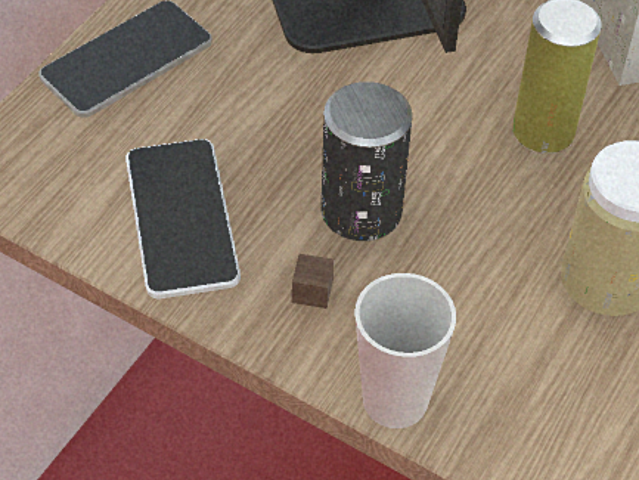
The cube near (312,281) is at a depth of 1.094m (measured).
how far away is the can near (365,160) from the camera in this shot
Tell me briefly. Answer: Depth: 1.069m.
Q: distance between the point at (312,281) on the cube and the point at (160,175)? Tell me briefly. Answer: 0.182m
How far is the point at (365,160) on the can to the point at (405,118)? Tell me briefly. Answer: 0.044m
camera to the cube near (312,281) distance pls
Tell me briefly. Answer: Using the given value, 1.094m.
